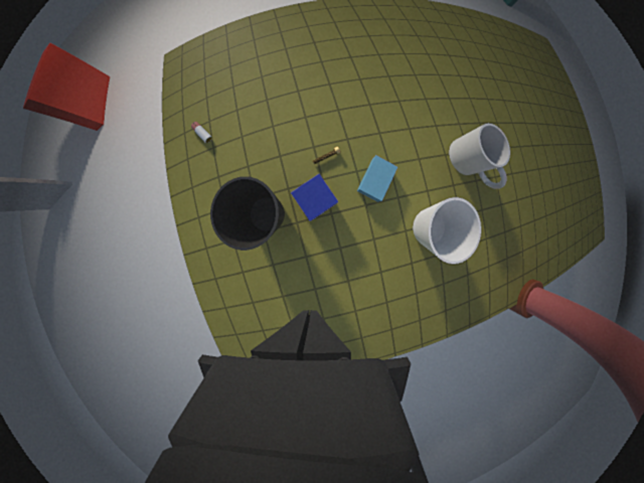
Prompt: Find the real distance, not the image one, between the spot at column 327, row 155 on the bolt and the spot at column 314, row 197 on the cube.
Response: roughly 80 mm

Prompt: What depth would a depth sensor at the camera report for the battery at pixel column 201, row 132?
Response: Close to 317 mm.

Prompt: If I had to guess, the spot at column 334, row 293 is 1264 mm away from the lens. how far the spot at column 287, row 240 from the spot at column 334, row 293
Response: Looks like 113 mm.

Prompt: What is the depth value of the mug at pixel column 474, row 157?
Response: Looks like 269 mm.

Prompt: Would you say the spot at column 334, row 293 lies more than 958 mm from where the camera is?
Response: No

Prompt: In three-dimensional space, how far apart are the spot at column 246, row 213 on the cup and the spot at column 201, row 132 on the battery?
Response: ~170 mm

